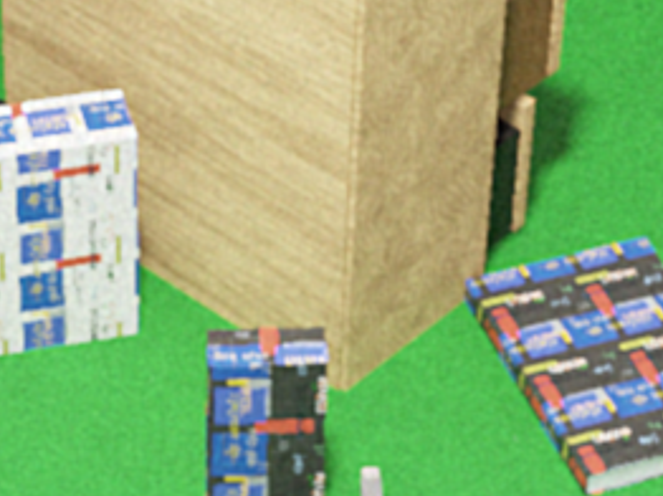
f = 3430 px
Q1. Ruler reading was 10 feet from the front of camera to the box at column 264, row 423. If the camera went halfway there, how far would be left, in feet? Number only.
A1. 5

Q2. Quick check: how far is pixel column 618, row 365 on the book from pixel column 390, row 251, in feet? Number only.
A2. 0.8

